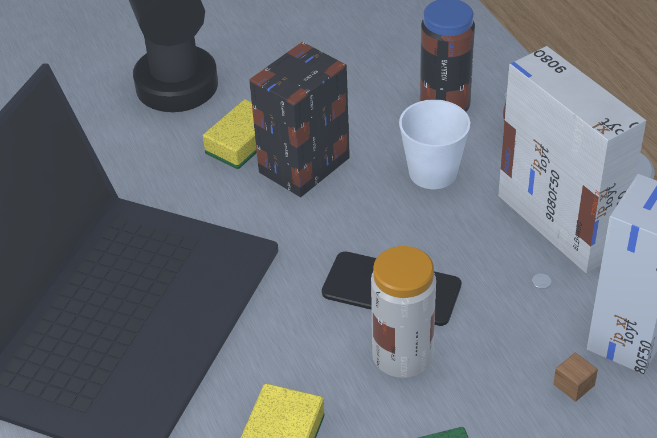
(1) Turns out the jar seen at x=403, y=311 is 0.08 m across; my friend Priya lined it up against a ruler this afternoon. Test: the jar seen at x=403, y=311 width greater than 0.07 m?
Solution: Yes
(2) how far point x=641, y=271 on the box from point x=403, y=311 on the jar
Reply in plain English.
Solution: It comes to 0.3 m.
